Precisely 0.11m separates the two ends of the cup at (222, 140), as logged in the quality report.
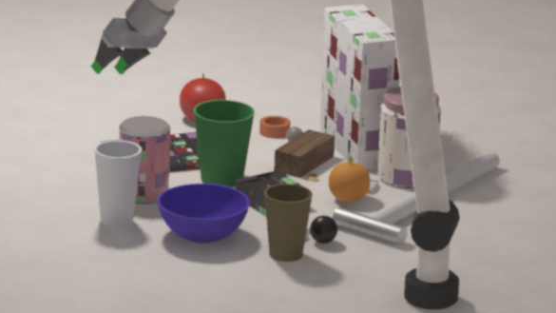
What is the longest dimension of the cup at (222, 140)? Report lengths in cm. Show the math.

Actual size ≈ 11.0 cm, as given
There's nothing to calculate: the length is 11.0 cm.
